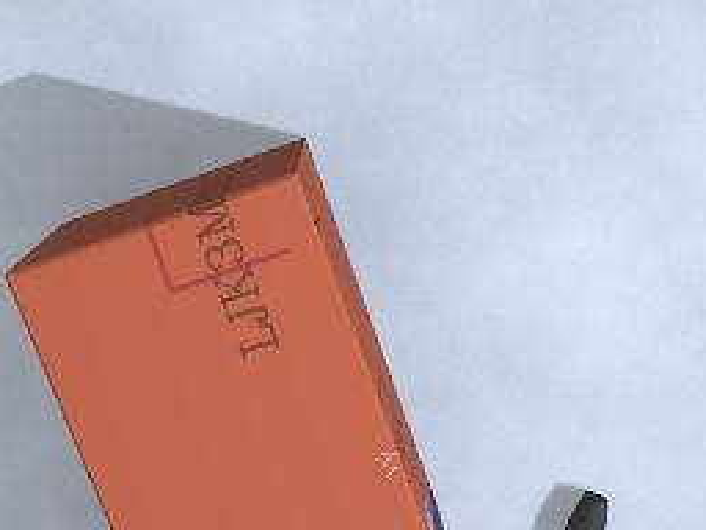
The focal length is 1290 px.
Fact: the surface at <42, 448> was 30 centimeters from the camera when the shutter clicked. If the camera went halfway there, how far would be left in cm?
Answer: 15
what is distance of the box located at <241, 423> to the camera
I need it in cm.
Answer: 24.4
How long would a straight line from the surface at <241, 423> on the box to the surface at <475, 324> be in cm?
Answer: 7.2
